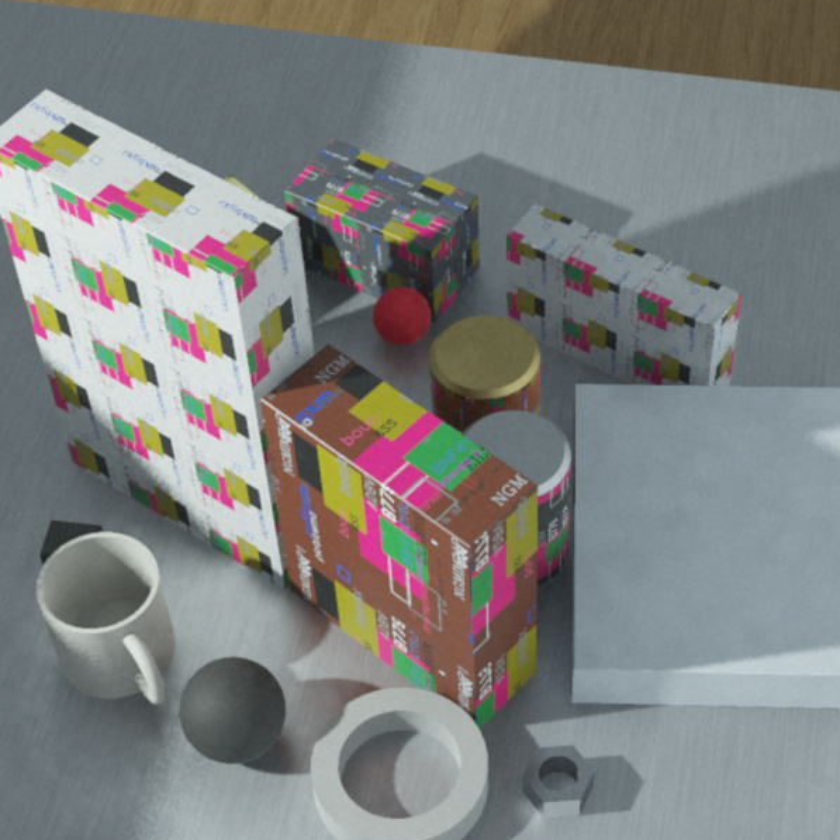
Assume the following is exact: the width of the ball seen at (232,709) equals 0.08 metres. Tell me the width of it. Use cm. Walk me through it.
Real span = 8.0 cm (your figure)
There's nothing to calculate: the width is 8.0 cm.
